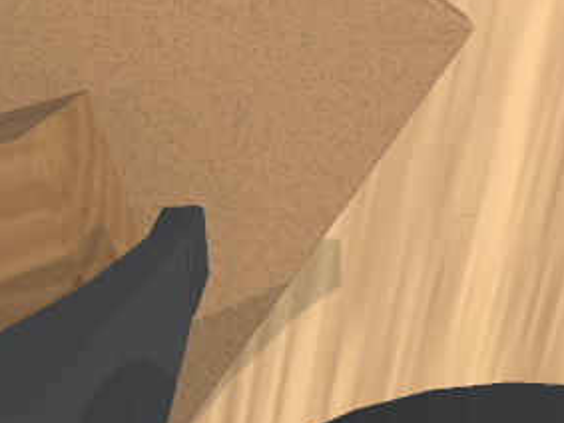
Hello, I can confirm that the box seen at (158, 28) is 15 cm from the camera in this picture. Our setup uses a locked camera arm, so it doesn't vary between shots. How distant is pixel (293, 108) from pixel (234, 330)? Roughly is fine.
4 cm

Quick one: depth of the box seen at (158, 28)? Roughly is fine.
15 cm

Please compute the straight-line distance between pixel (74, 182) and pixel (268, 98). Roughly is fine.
4 cm

